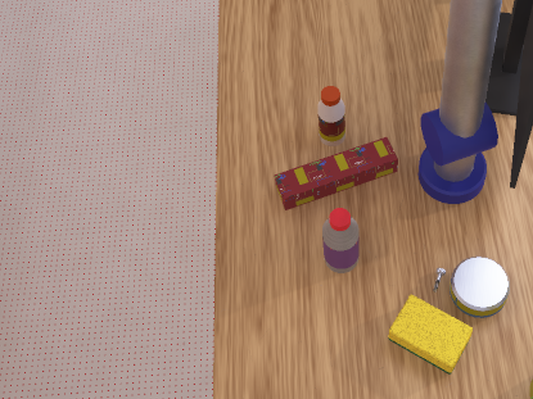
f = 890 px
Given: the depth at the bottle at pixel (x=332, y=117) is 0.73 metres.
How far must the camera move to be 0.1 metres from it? 0.63 metres
